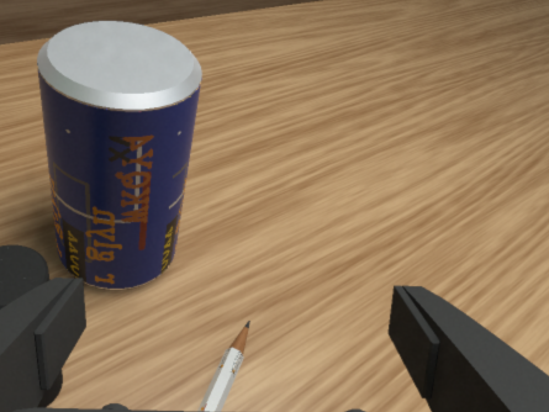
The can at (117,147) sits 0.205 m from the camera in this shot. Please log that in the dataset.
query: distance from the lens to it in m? 0.205 m.
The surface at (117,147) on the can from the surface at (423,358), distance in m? 0.145 m.
